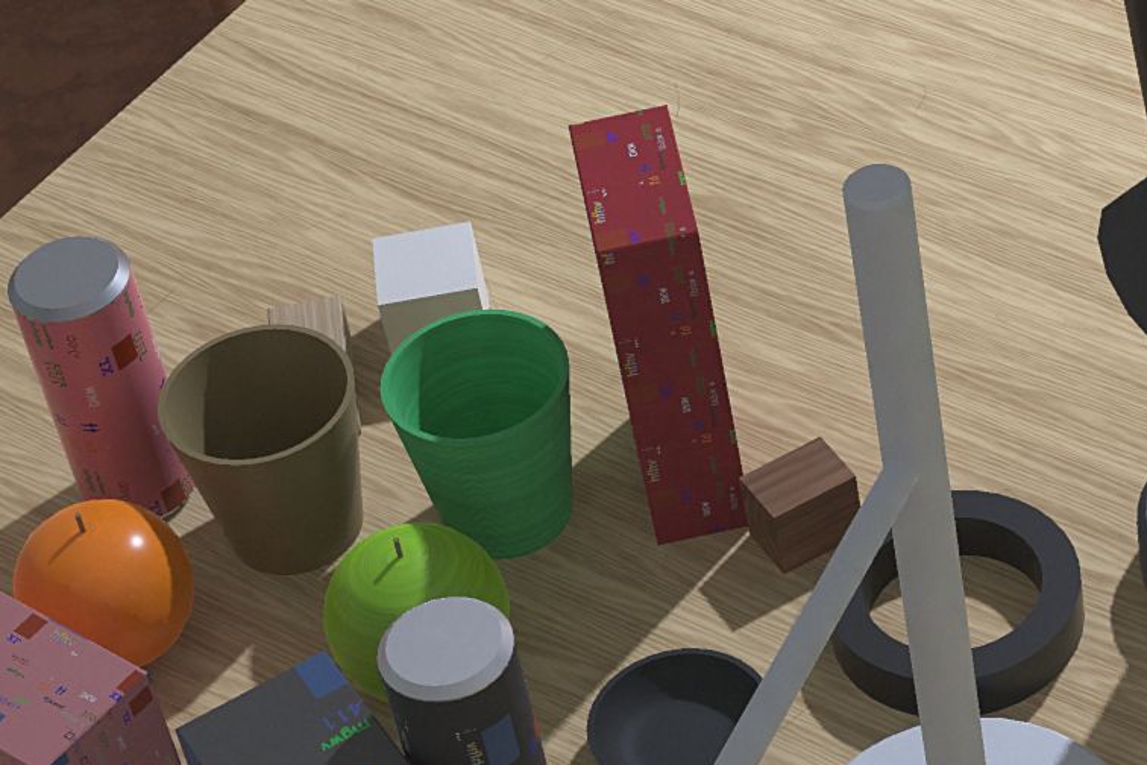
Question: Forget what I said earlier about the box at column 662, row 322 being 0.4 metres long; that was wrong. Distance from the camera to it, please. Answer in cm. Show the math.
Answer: True size ≈ 19.1 cm
Opposite edges: (619, 114), (708, 533)
Size in the image = √((708 − 619)² + (533 − 114)²) = 428 px
Focal length ≈ 3890 px
Distance = focal length × true size ÷ size in the image = 3890 × 19.1 ÷ 428 = 173.6 cm
